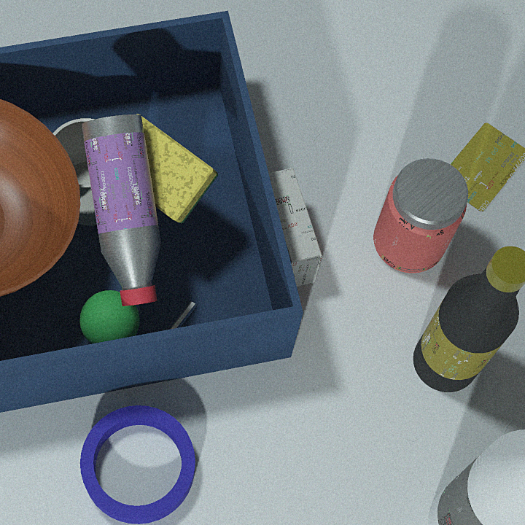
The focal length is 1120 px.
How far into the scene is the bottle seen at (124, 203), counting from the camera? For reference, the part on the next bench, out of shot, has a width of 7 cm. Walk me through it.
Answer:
Physical size ≈ 5.0 cm
Endpoints: (96, 214), (155, 205)
Size in the image = sqrt((155 - 96)^2 + (214 - 205)^2) = 60 px
Depth = focal length * physical size / size in the image = 1120 * 5.0 / 60 = 93.3 cm
